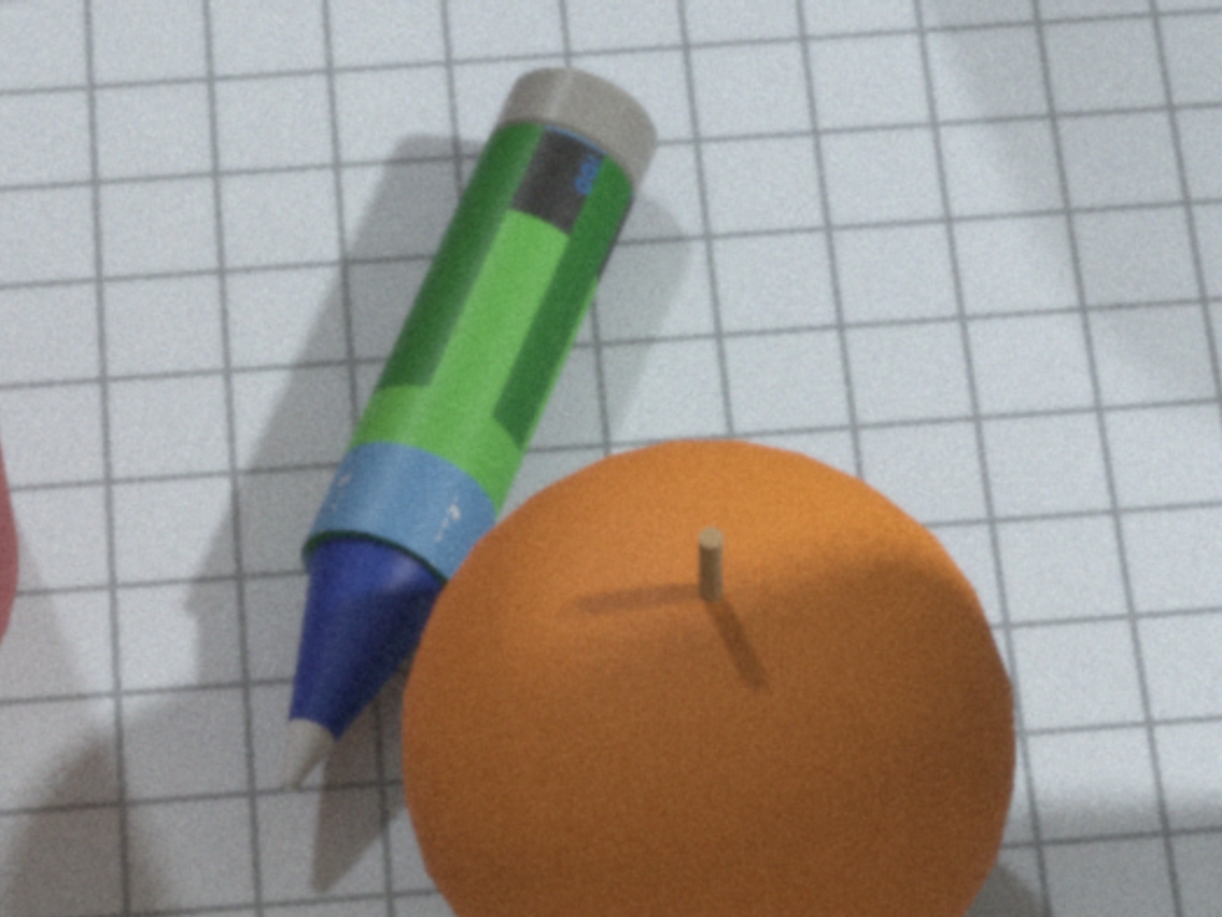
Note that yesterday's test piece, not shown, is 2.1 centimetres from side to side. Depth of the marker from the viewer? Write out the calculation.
True size ≈ 1.9 cm
Edges: (369, 399), (519, 467)
Size in the image = √((519 - 369)² + (467 - 399)²) = 165 px
Focal length ≈ 5510 px
Distance from the camera = focal length × true size / size in the image = 5510 × 1.9 / 165 = 63.4 cm
